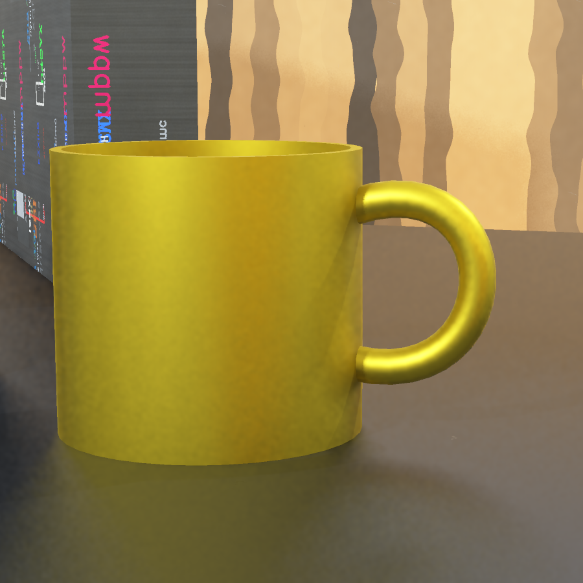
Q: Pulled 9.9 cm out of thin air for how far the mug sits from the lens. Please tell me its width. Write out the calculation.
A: Depth ~ 40.3 cm
Opposite edges: (53, 306), (495, 293)
Apparent size = sqrt((495 - 53)**2 + (306 - 293)**2) = 442 px
Focal length ~ 1520 px
True size = depth * apparent size / focal length = 40.3 * 442 / 1520 = 11.7 cm
